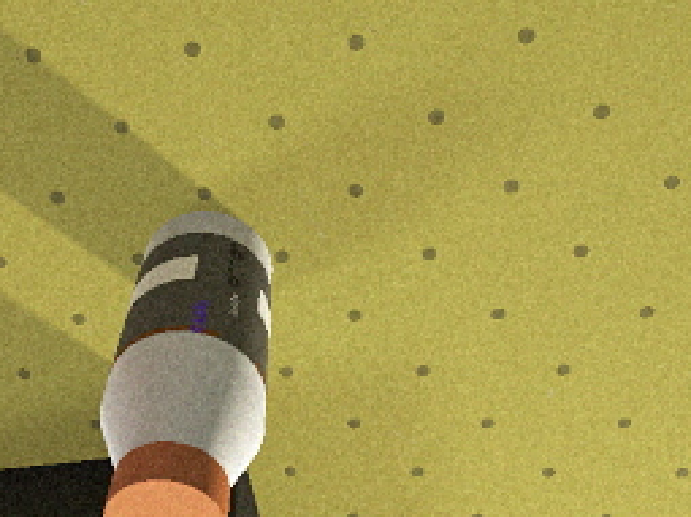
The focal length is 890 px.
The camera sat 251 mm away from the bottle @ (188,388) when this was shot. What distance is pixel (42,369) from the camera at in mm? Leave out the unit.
369
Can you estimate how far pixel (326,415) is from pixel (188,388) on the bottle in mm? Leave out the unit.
144
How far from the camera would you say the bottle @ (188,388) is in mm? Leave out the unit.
251
